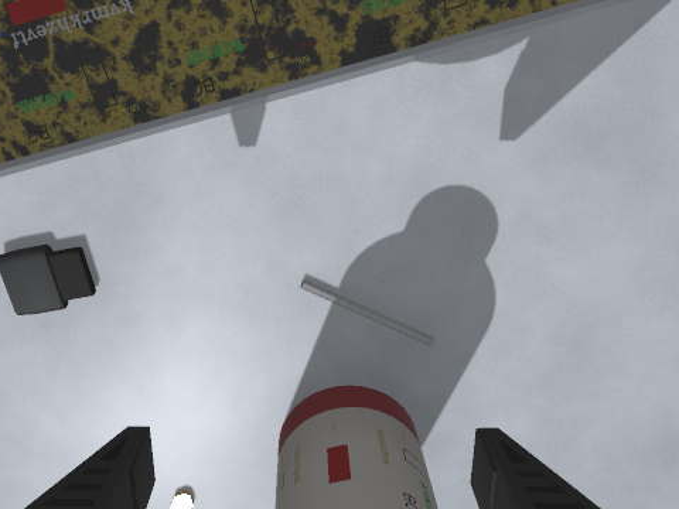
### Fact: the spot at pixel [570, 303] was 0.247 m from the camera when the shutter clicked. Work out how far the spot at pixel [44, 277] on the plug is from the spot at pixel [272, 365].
It comes to 0.089 m.

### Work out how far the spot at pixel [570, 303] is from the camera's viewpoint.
From what you told me, 0.247 m.

